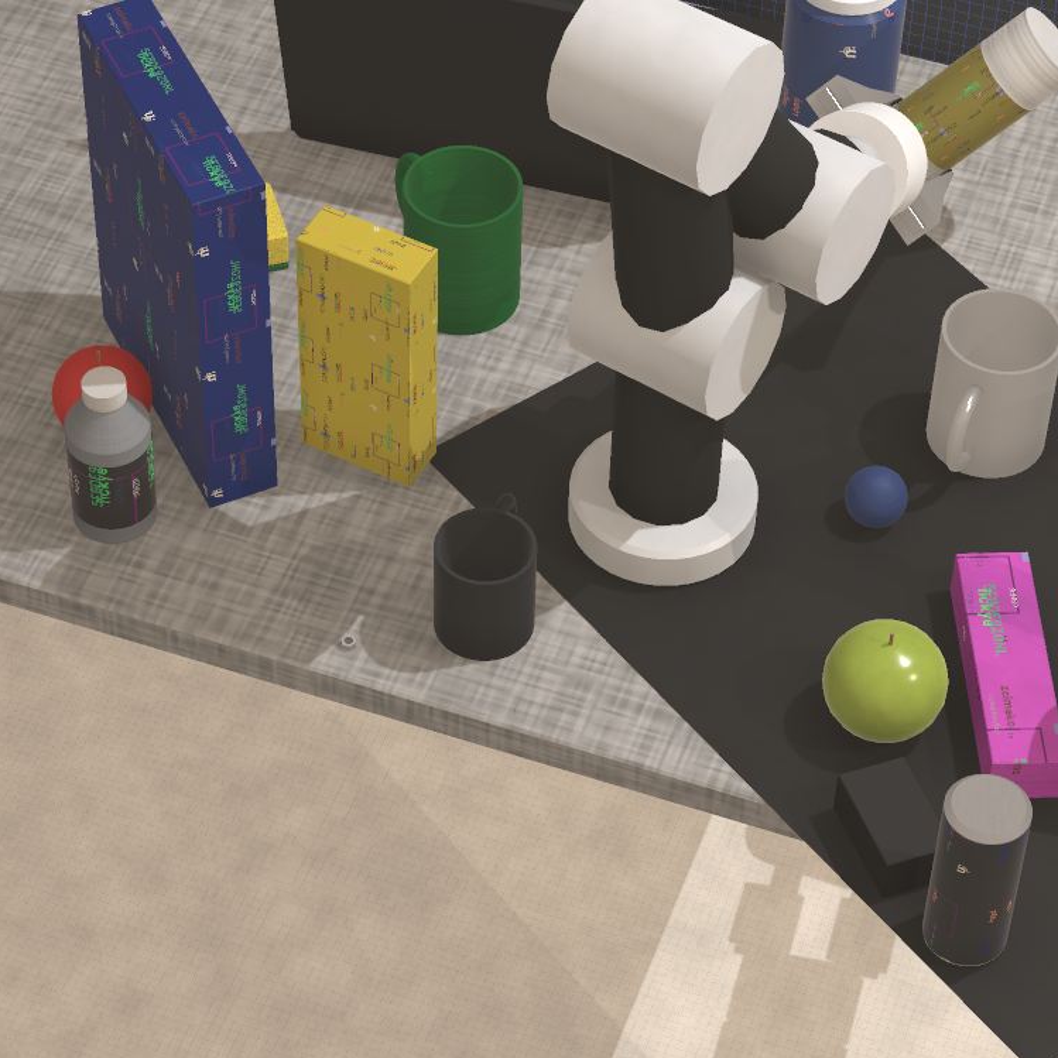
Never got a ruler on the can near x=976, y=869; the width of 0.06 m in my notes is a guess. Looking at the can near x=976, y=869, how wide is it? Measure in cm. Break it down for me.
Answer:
Depth ≈ 224.1 cm
Opposite edges: (933, 861), (1019, 878)
Apparent size = √((1019 - 933)² + (878 - 861)²) = 88 px
Focal length ≈ 3710 px
Physical size = depth · apparent size / focal length = 224.1 · 88 / 3710 = 5.3 cm
